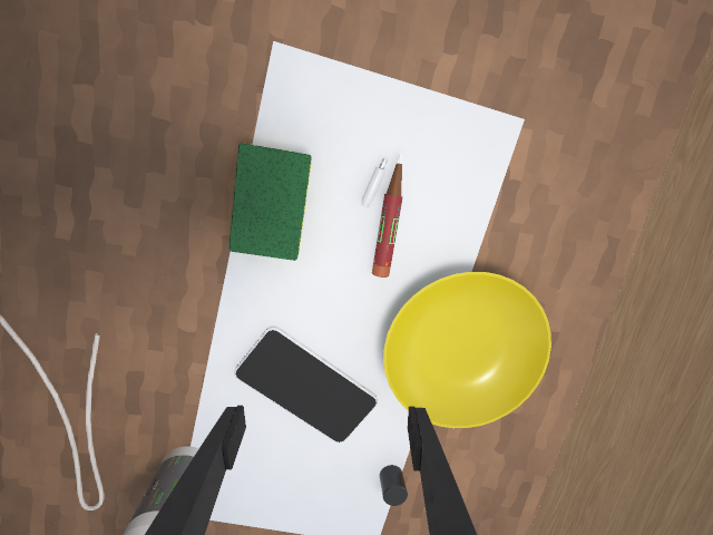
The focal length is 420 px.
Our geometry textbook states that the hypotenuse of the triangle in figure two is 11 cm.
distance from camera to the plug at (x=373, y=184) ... 42 cm
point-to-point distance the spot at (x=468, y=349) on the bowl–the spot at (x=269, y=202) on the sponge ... 27 cm
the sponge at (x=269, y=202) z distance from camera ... 40 cm
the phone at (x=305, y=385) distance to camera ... 47 cm
